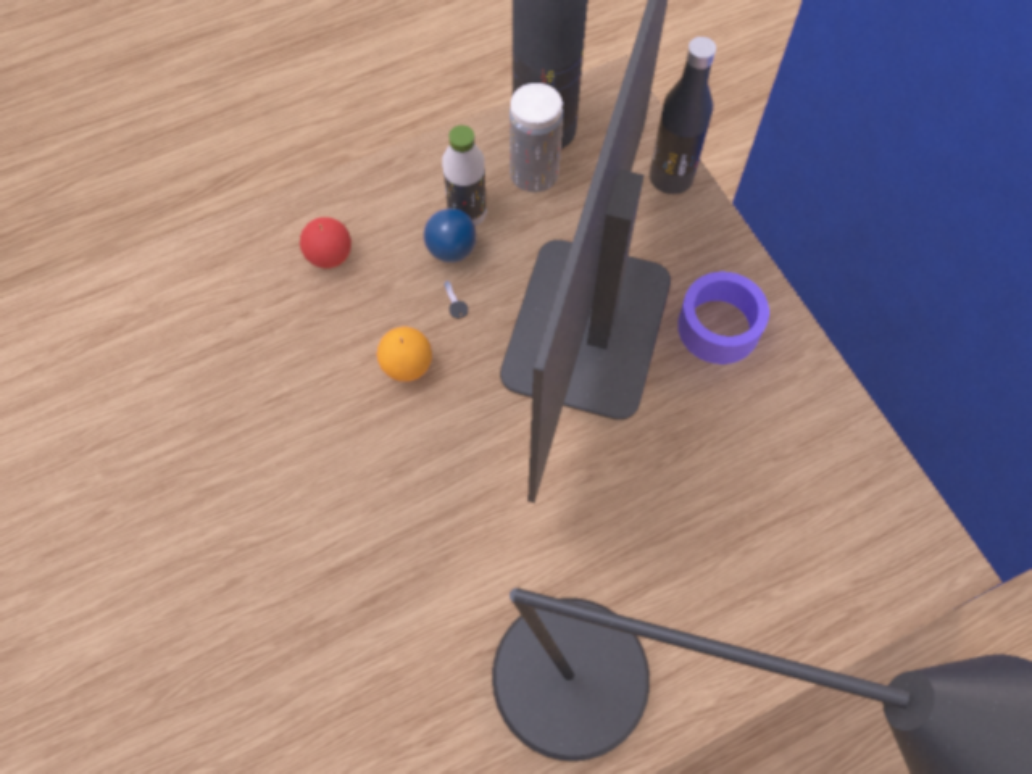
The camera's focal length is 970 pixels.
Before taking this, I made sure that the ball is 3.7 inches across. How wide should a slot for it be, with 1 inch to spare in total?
4.7 inches
